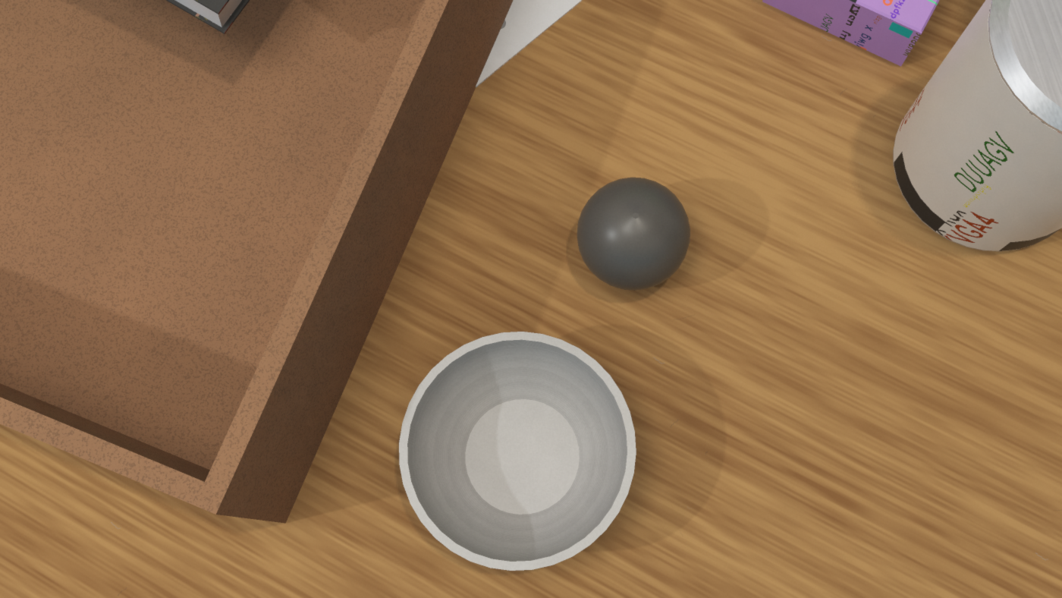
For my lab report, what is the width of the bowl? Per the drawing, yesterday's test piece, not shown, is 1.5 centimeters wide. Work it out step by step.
Depth ≈ 35.8 cm
Endpoints: (399, 451), (636, 451)
Span in pixels = 636 - 399 = 237 px
Focal length ≈ 1020 px
Actual span = depth * span in pixels / focal length = 35.8 * 237 / 1020 = 8.3 cm
